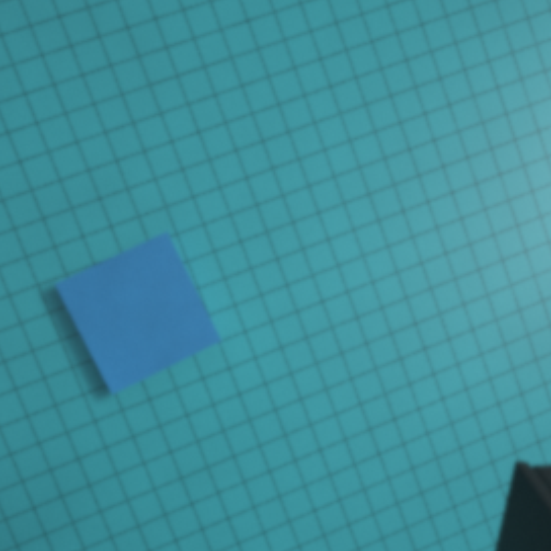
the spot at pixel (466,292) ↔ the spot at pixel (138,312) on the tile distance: 5 inches
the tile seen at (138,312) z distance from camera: 8 inches
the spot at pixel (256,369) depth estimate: 8 inches
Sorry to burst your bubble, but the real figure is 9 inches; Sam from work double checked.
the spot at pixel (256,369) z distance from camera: 9 inches
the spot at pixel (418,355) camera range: 9 inches
